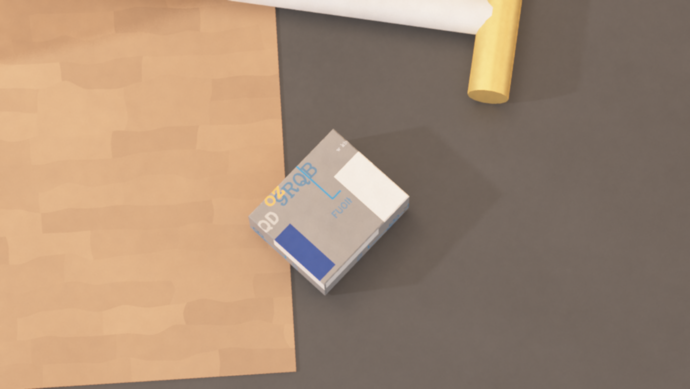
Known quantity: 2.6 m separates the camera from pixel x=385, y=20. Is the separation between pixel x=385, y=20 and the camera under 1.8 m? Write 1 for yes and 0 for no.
0
